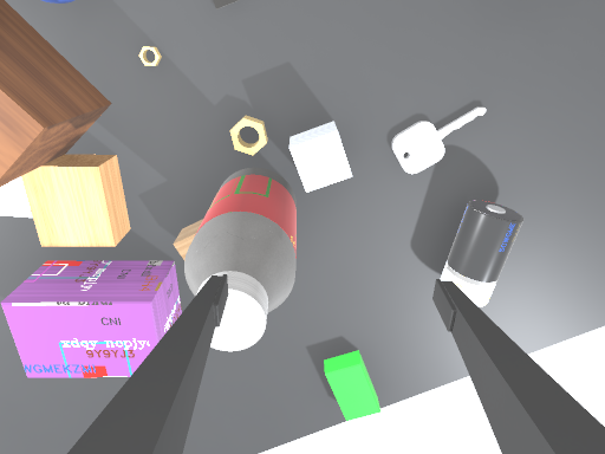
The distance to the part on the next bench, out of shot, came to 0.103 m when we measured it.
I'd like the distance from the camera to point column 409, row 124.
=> Point column 409, row 124 has a depth from the camera of 0.252 m.
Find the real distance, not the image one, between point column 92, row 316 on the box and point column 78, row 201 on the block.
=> The segment joining point column 92, row 316 on the box and point column 78, row 201 on the block has a length of 0.068 m.
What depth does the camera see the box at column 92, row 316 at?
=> The distance from the camera to the box at column 92, row 316 is 0.247 m.
